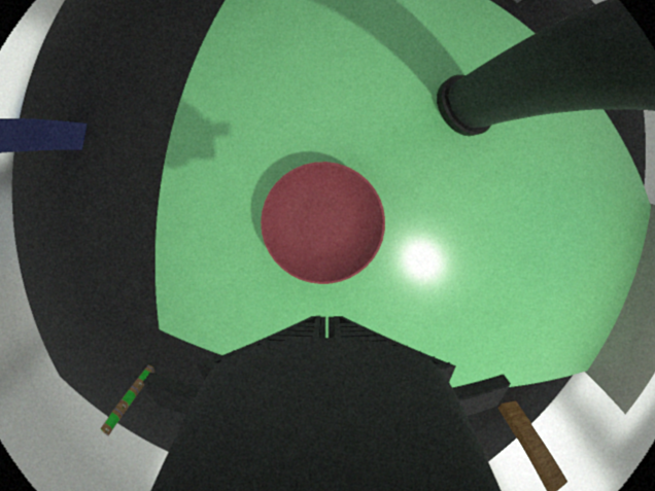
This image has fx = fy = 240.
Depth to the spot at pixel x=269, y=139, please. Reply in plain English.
In camera coordinates, the spot at pixel x=269, y=139 has a depth of 27.3 cm.
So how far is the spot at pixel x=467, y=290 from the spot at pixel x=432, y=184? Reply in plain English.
A straight line from the spot at pixel x=467, y=290 to the spot at pixel x=432, y=184 would be 18.2 cm long.
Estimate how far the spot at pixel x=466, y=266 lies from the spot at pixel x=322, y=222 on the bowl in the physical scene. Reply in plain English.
Going straight from the spot at pixel x=322, y=222 on the bowl to the spot at pixel x=466, y=266 covers 22.9 cm.
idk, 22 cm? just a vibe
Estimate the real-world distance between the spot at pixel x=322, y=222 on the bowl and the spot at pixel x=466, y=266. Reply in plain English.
From the spot at pixel x=322, y=222 on the bowl to the spot at pixel x=466, y=266 it is 22.9 cm.
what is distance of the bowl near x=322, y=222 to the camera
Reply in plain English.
The bowl near x=322, y=222 is at a depth of 29.9 cm.
